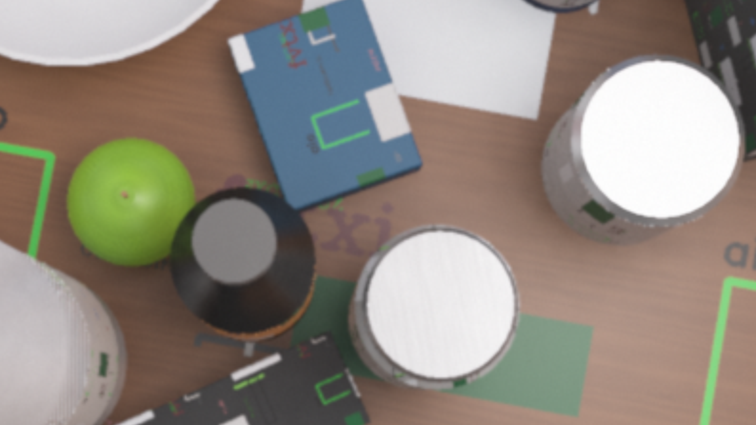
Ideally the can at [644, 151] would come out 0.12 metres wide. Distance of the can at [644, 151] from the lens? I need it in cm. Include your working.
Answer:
Physical size ≈ 7.1 cm
Endpoints: (604, 75), (679, 225)
Apparent size = √((679 − 604)² + (225 − 75)²) = 168 px
Focal length ≈ 1880 px
Depth = focal length × physical size ÷ apparent size = 1880 × 7.1 ÷ 168 = 79.5 cm
